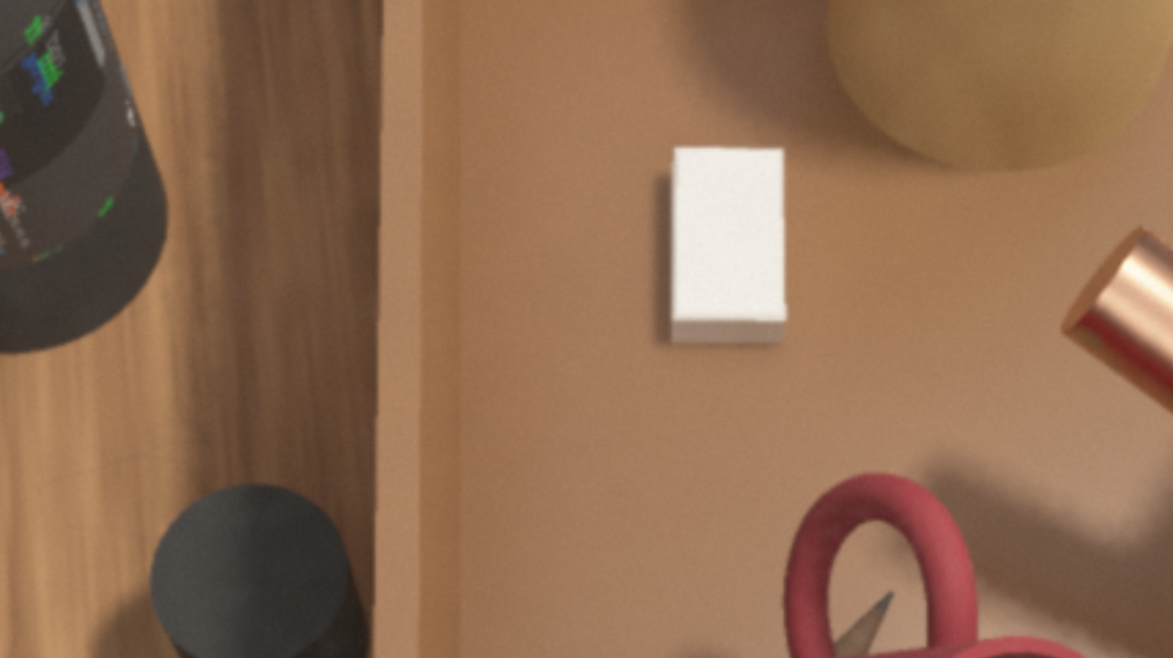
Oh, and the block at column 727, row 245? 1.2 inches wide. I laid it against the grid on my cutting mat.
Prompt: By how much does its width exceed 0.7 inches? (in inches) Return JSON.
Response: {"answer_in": 0.5}

